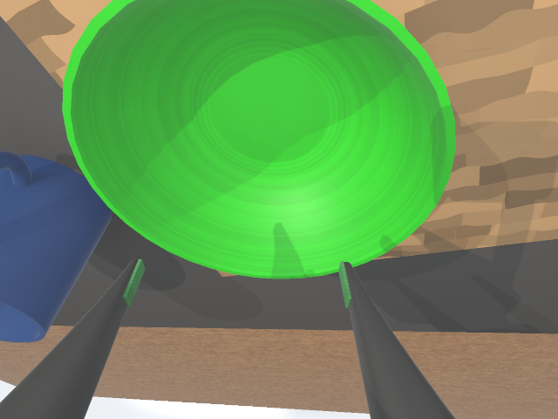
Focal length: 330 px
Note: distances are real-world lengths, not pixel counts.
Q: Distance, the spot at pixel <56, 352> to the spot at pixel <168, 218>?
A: about 4.5 inches
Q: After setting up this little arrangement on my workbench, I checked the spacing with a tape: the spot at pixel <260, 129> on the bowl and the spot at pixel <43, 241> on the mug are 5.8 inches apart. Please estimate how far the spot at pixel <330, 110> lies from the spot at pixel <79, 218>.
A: about 7.1 inches
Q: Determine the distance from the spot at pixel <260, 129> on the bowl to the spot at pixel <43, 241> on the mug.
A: 5.8 inches
